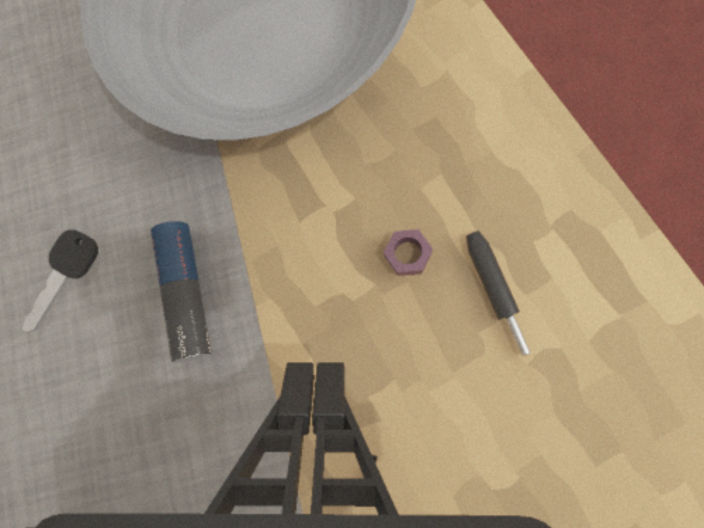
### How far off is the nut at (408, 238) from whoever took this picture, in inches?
roughly 9 inches

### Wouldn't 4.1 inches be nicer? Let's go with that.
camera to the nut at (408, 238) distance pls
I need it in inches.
roughly 9 inches

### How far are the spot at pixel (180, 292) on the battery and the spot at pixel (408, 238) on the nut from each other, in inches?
roughly 4.2 inches

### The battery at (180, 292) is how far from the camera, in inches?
roughly 8.8 inches

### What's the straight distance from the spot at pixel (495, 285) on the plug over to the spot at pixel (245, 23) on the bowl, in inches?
roughly 7.4 inches

